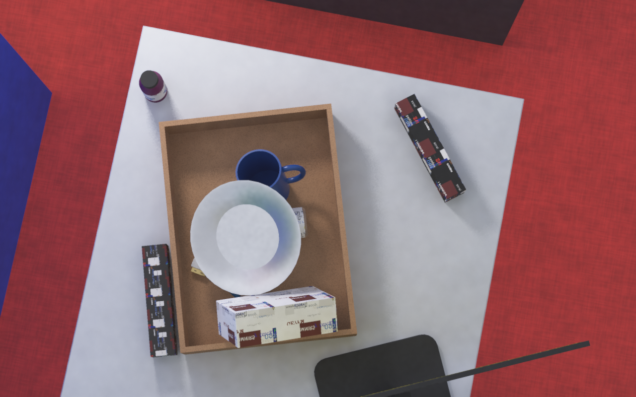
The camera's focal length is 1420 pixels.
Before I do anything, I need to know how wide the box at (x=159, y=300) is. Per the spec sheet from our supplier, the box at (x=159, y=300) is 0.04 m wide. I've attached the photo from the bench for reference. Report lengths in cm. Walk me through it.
Real size = 4.0 cm (given)
There's nothing to calculate: the width is 4.0 cm.
